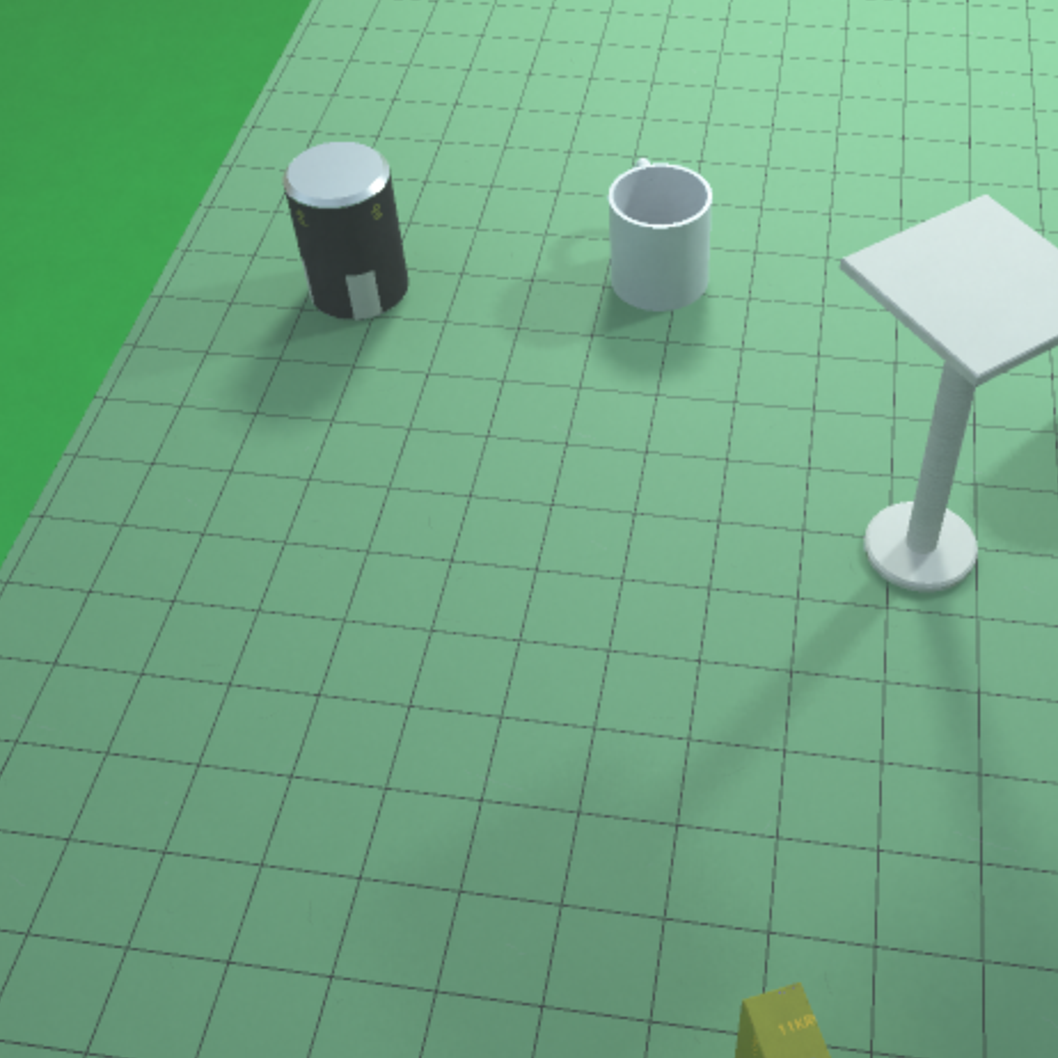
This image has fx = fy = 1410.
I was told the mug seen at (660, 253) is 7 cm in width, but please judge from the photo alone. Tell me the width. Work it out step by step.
Distance from the camera ≈ 100.9 cm
Endpoints: (610, 234), (708, 234)
Apparent span = 708 - 610 = 98 px
Actual span = distance from the camera * apparent span / focal length = 100.9 * 98 / 1410 = 7.0 cm
